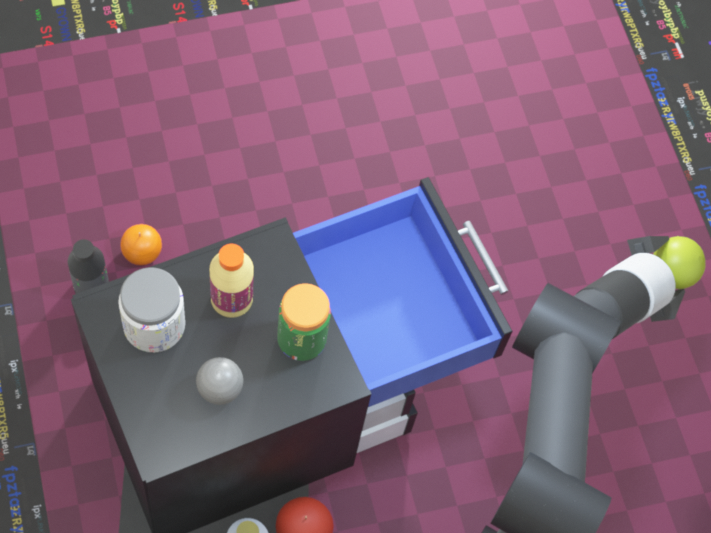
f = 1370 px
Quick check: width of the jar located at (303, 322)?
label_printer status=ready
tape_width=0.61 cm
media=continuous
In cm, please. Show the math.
Distance from the camera ≈ 162.1 cm
Opposite edges: (278, 320), (328, 324)
Size in the image = √((328 − 278)² + (324 − 320)²) = 50 px
Actual size = distance from the camera × size in the image ÷ focal length = 162.1 × 50 ÷ 1370 = 5.9 cm
